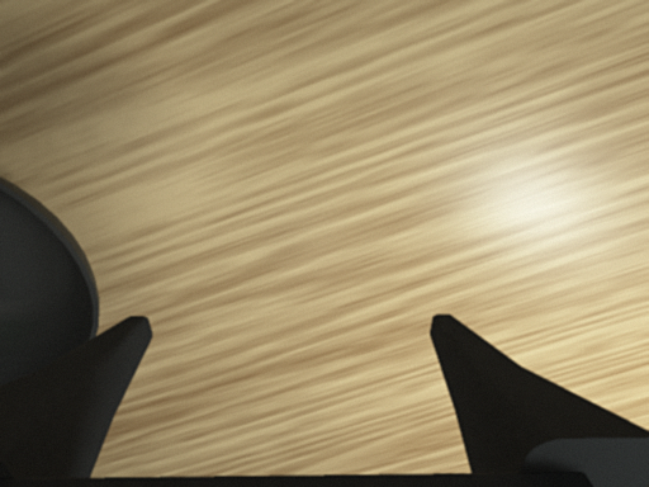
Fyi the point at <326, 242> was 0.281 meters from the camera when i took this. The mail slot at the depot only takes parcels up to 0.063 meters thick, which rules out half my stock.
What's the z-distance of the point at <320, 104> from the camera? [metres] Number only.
0.233
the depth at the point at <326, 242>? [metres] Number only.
0.281
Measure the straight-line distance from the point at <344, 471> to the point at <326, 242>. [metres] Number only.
0.316
